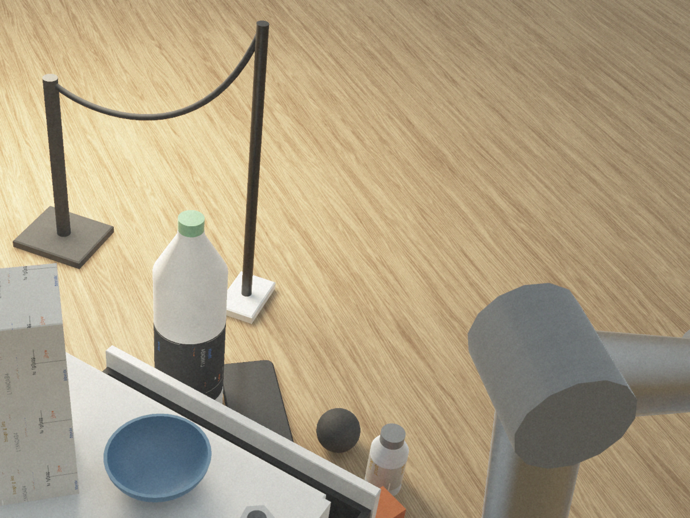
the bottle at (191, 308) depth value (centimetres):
116
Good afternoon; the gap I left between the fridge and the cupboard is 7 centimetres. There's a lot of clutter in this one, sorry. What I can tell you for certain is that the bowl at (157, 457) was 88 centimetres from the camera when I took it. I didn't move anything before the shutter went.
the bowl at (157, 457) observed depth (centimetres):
88
